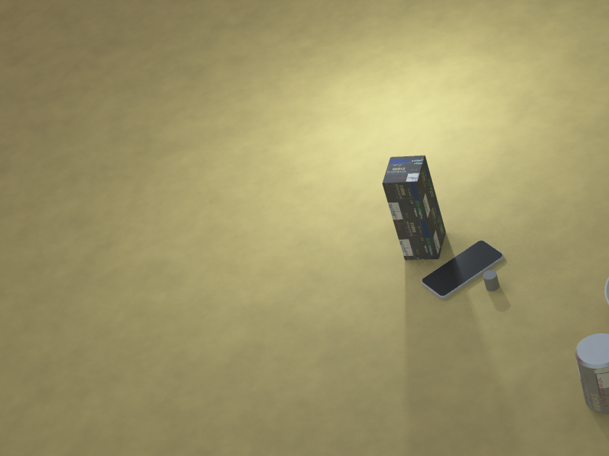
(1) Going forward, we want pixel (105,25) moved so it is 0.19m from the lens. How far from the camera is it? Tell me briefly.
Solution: Close to 3.83m.
